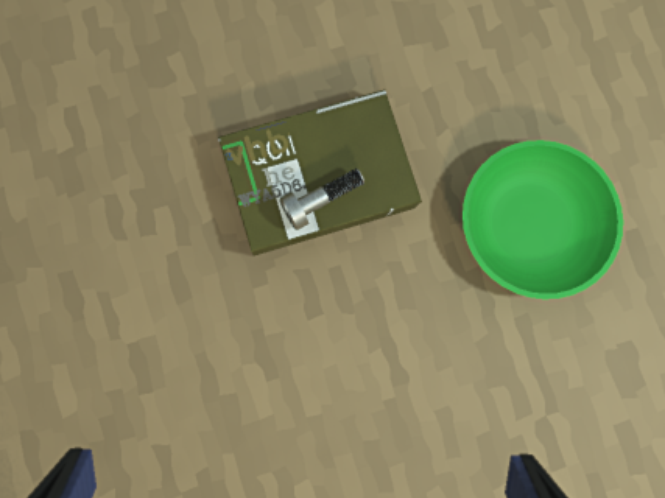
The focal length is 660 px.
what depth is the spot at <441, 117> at Around 0.383 m.
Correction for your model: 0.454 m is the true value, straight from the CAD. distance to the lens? 0.454 m.
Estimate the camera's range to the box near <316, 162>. Around 0.417 m.
